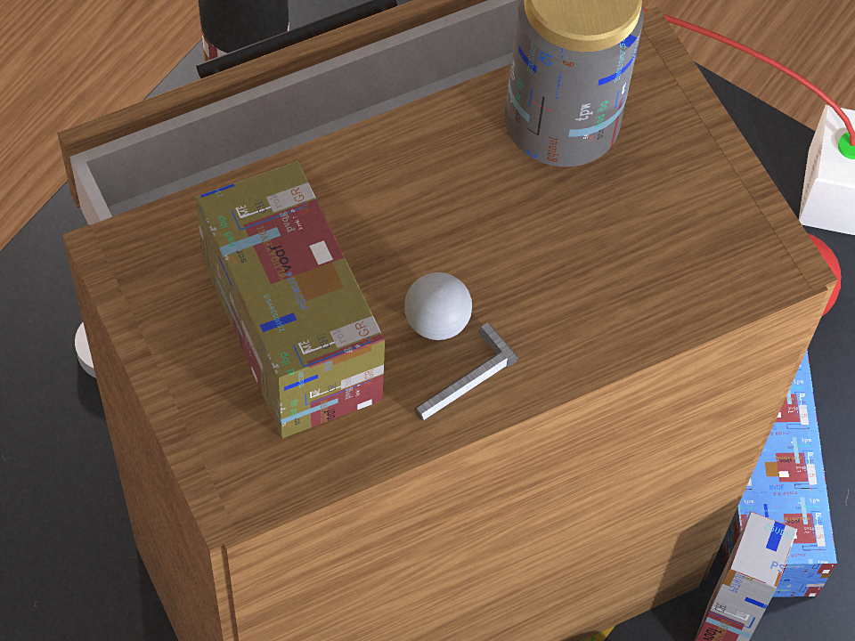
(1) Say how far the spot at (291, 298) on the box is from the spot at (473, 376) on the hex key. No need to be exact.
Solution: 5 in
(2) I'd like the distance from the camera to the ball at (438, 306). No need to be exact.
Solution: 46 in
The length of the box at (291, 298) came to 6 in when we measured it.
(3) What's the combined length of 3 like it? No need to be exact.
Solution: 18 in
